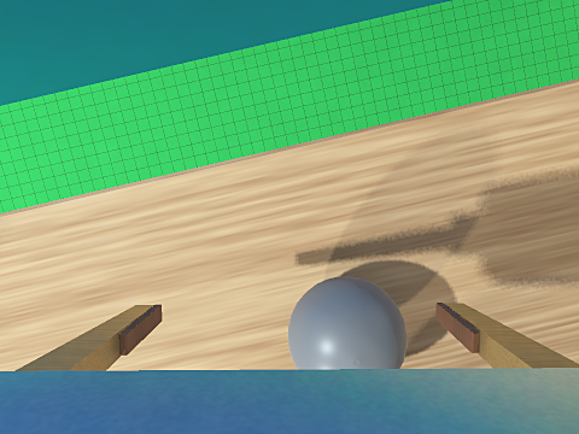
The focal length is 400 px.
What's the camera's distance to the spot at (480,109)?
The depth at the spot at (480,109) is 20.8cm.
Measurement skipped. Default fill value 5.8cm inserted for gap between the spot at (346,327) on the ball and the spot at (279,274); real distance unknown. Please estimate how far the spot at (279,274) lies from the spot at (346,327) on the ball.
Between the spot at (346,327) on the ball and the spot at (279,274), the distance is 6.2cm.
